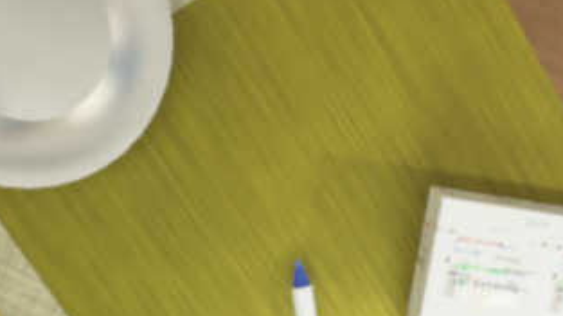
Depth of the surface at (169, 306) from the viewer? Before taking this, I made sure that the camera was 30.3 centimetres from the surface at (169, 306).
It's 30.3 centimetres away.

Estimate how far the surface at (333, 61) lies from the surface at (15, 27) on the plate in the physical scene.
I get 15 centimetres.

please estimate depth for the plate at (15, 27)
That's 29.5 centimetres.

